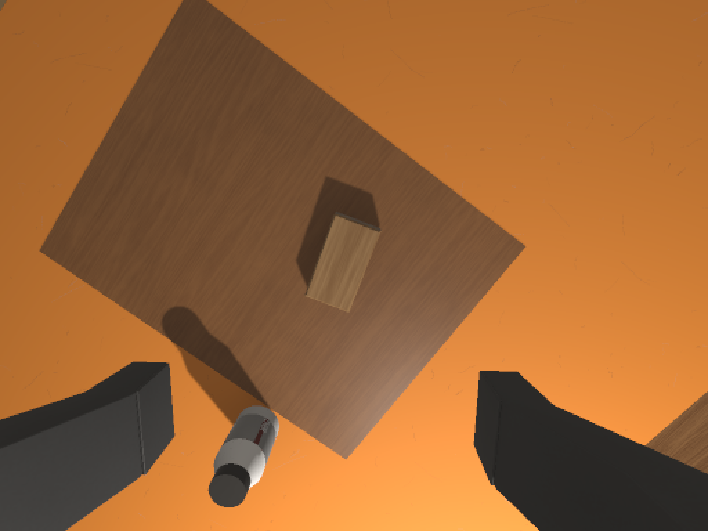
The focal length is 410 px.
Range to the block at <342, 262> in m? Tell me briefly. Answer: Somewhere near 0.353 m.
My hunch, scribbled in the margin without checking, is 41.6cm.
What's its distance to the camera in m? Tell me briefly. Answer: Around 0.353 m.
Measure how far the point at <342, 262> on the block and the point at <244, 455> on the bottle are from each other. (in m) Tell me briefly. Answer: My estimate is 0.18 m.
